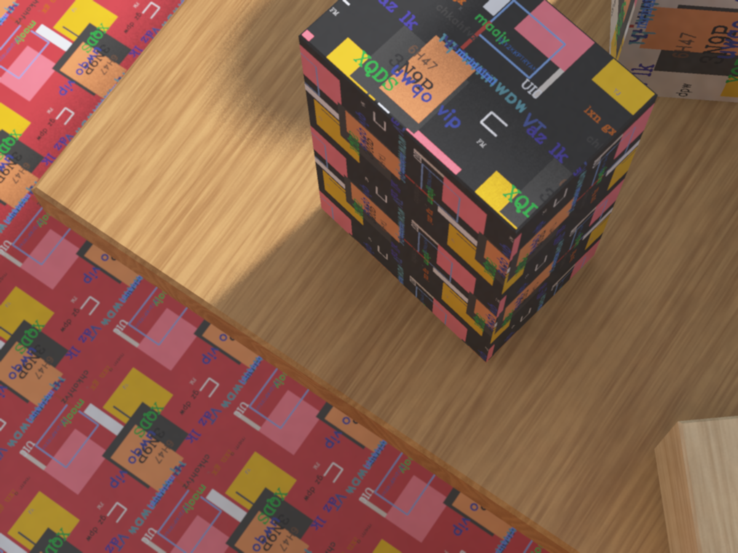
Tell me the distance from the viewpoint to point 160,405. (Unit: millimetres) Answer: 1488 mm
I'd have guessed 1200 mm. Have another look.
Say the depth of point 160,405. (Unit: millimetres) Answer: 1488 mm
